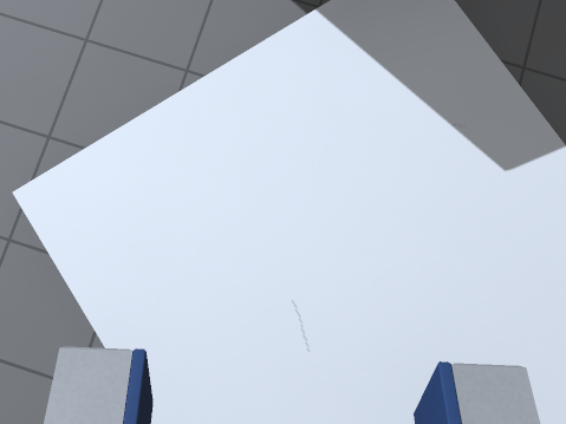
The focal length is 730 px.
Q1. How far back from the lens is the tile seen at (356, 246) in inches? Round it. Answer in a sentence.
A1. Relative to the camera, the tile seen at (356, 246) sits at a depth of 6 inches.

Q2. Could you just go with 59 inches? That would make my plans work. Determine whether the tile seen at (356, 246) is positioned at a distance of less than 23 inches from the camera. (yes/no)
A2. Yes.

